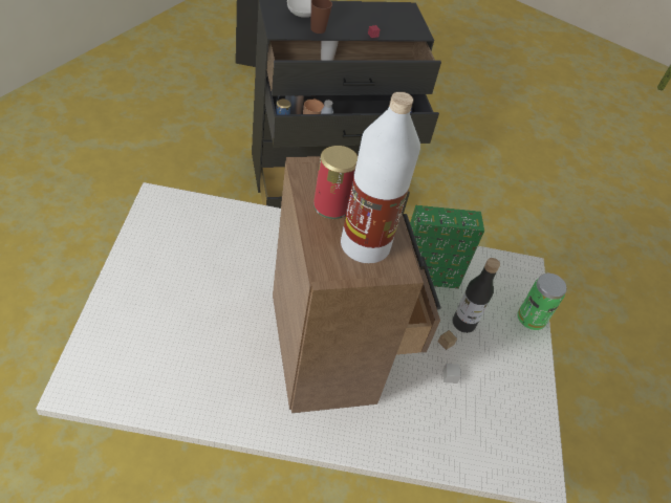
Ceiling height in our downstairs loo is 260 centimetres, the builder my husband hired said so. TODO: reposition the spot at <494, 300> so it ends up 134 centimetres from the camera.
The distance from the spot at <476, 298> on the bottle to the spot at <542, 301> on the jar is 17 centimetres.
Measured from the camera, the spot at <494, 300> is 168.8 centimetres away.
